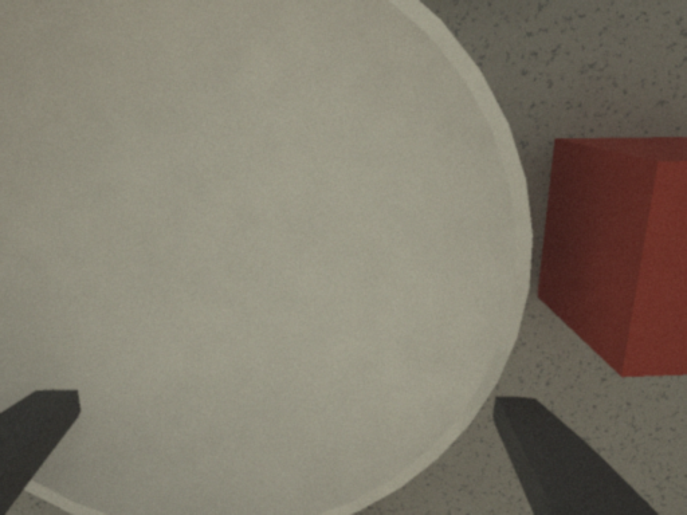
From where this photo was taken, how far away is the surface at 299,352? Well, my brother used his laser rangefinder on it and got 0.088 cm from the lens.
I think there's been a mix-up: it looks like 13.3 cm, not 0.088 cm.

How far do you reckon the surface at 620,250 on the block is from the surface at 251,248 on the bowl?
About 7.6 cm.

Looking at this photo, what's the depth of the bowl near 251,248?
About 12.4 cm.

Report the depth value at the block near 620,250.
About 9.8 cm.

